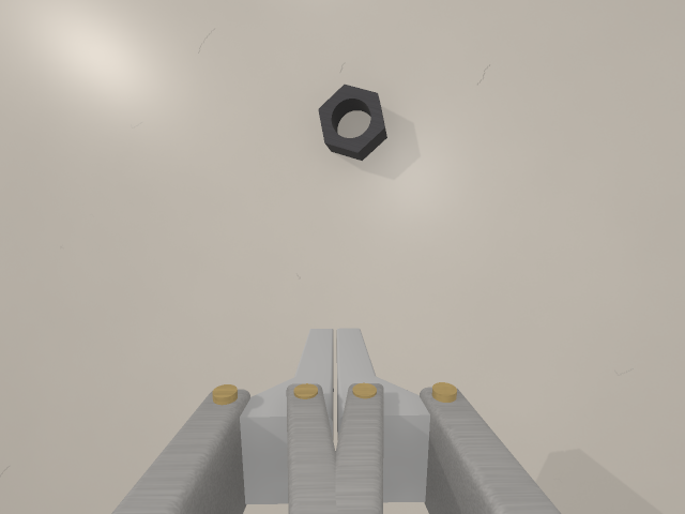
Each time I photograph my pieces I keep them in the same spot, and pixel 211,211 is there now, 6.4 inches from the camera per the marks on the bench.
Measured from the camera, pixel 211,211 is 6.4 inches away.
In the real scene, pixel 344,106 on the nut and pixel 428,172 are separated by 1.5 inches, point to point.
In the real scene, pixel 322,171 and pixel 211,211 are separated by 1.8 inches, point to point.
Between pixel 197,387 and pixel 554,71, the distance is 6.7 inches.
